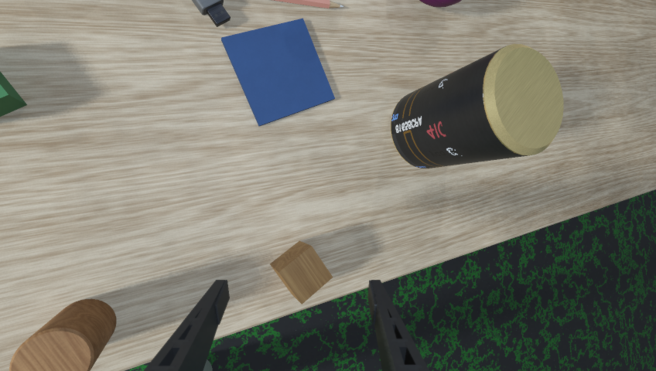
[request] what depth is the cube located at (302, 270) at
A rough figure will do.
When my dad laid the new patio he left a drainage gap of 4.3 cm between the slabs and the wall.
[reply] ~22 cm.
